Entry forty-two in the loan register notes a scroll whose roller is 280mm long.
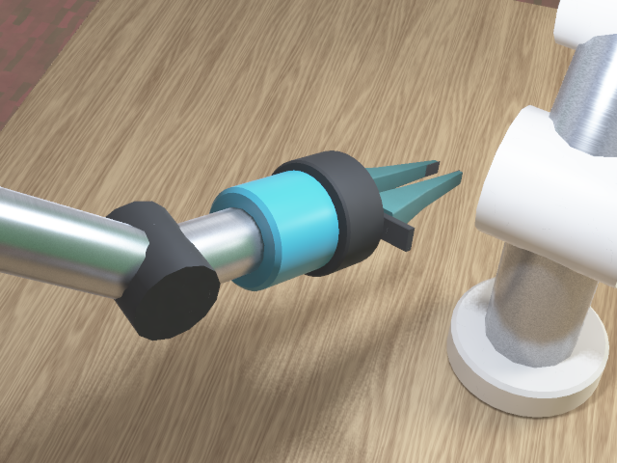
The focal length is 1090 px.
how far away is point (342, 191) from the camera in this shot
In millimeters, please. ~695mm.
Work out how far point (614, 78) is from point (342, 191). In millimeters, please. ~236mm.
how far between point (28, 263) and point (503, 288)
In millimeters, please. ~455mm.
